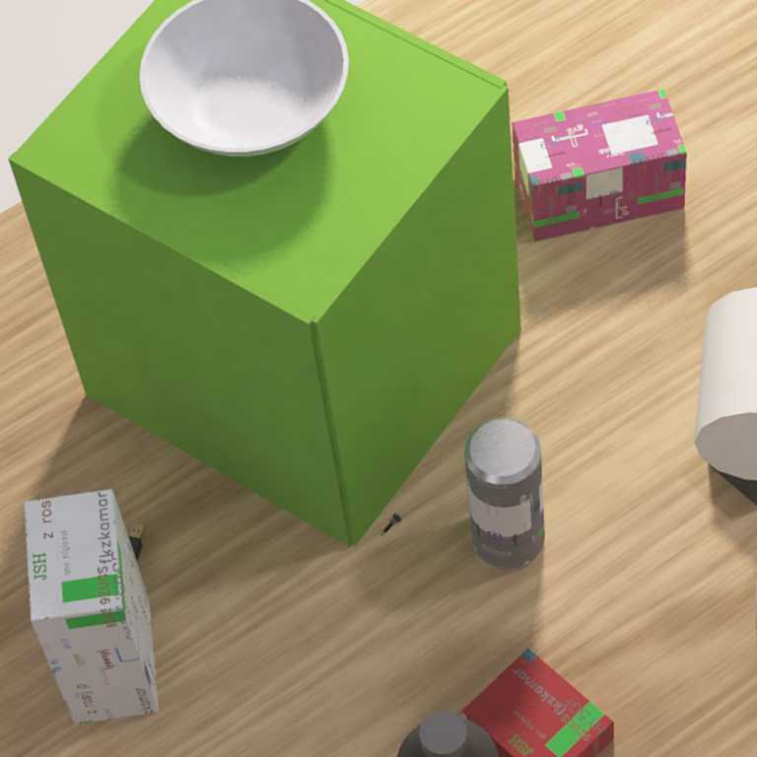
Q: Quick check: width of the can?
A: about 0.05 m
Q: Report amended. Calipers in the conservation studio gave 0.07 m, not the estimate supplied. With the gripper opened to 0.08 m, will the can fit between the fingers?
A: yes
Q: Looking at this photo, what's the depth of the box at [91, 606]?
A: about 2.32 m
